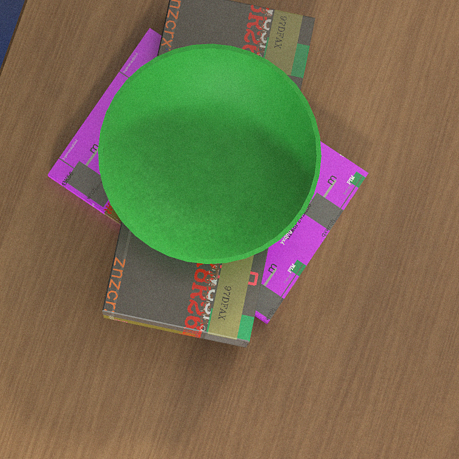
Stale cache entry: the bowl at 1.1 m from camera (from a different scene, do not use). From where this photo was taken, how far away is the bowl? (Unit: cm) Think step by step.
Real size ≈ 13.8 cm
Edges: (110, 104), (309, 203)
Size in pixels = √((309 − 110)² + (203 − 104)²) = 222 px
Focal length ≈ 2080 px
Depth = focal length × real size / size in pixels = 2080 × 13.8 / 222 = 129.3 cm
